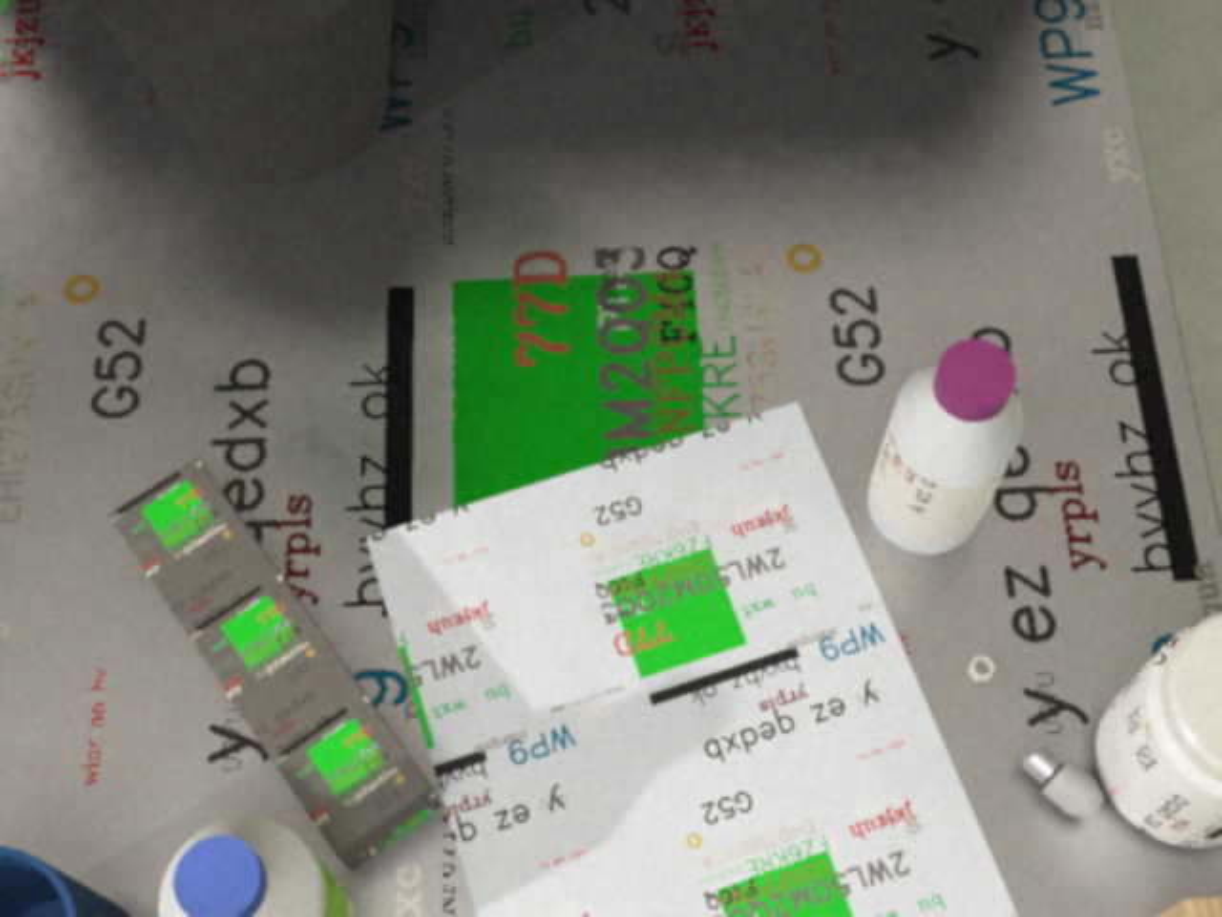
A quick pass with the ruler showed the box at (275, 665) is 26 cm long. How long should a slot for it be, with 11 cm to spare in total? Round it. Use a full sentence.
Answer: That would be 37 cm.
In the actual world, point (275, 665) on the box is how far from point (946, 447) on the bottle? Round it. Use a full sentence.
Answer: The segment joining point (275, 665) on the box and point (946, 447) on the bottle has a length of 40 cm.
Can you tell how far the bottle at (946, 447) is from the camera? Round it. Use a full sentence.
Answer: Along the camera's viewing axis, the bottle at (946, 447) is 92 cm out.
